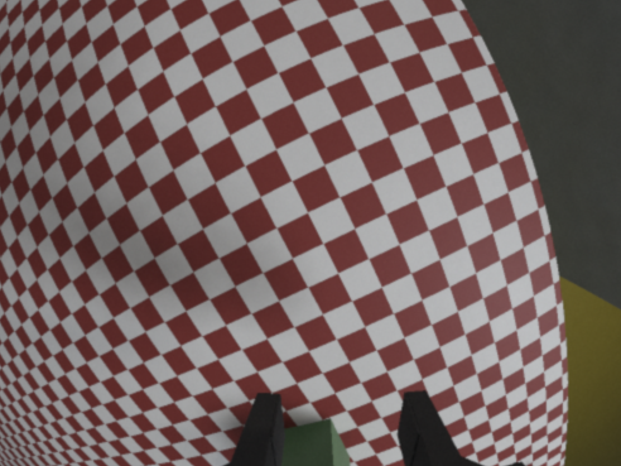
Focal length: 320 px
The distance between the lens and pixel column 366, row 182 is 13 cm.
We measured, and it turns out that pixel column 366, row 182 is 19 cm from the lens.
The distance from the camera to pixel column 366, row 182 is 19 cm.
